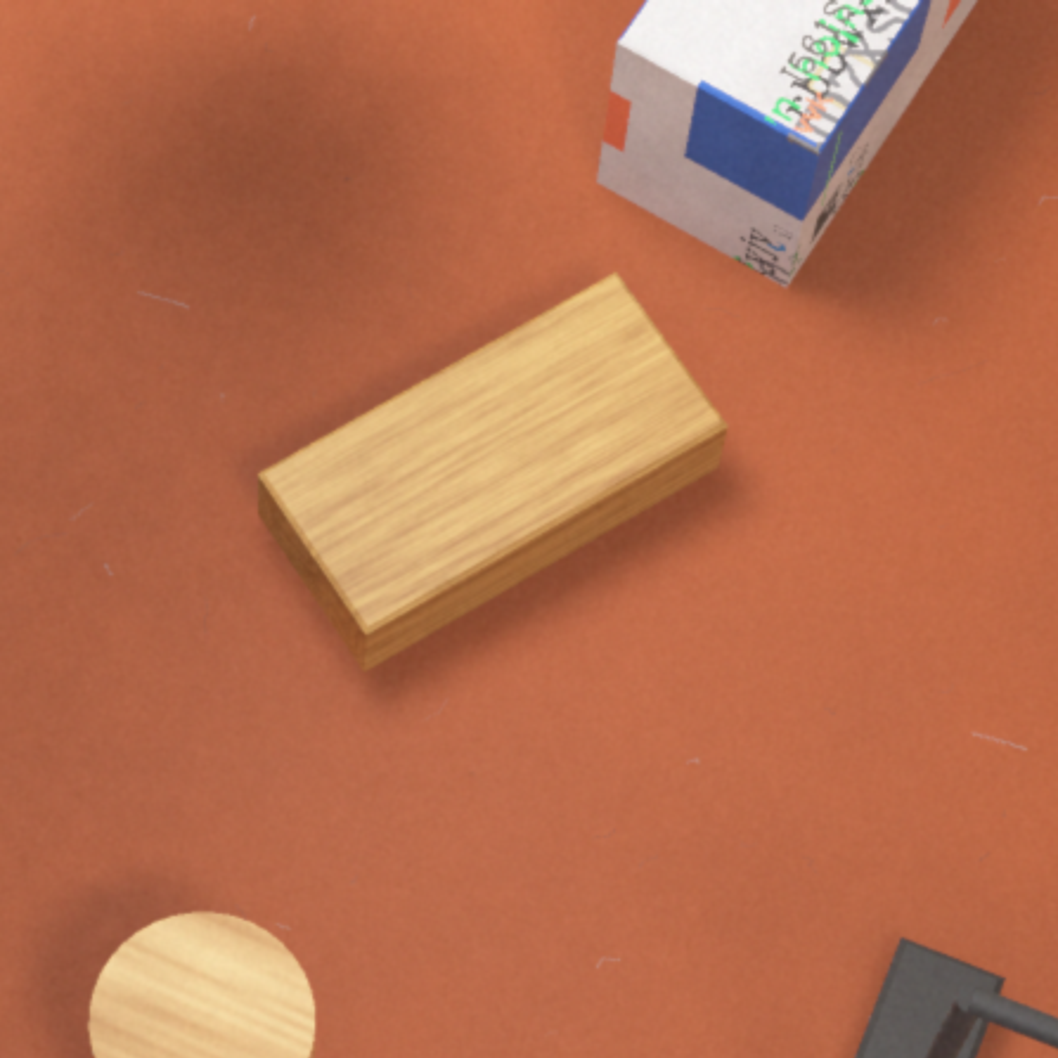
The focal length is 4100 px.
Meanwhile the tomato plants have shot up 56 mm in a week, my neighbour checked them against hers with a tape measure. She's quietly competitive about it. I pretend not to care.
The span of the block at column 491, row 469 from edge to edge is 61 mm.
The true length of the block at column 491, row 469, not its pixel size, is 124 mm.
